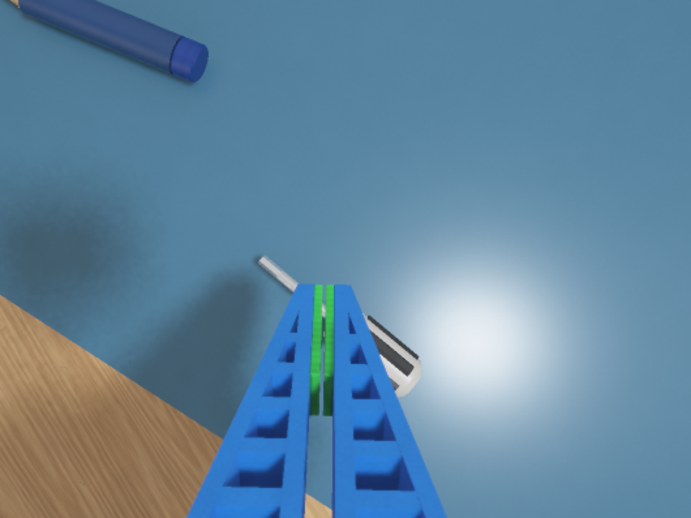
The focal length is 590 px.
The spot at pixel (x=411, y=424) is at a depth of 25 cm.
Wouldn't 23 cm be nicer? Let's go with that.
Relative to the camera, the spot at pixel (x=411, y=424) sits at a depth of 25 cm.
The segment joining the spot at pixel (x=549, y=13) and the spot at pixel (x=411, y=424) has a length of 19 cm.
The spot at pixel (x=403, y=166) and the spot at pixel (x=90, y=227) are 14 cm apart.
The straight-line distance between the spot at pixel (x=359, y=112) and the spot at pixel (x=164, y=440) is 17 cm.
